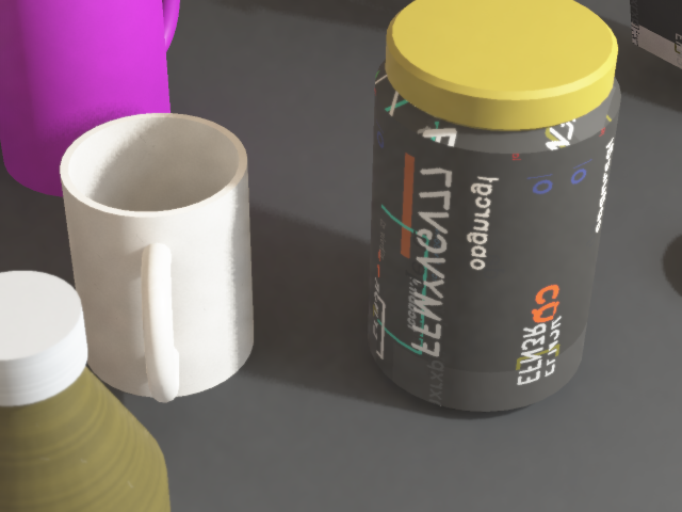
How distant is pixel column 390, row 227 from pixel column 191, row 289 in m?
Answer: around 0.075 m
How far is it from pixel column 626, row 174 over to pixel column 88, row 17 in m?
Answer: around 0.255 m
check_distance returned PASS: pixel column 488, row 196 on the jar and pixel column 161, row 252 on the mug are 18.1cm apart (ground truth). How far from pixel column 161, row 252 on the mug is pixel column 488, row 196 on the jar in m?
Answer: 0.181 m
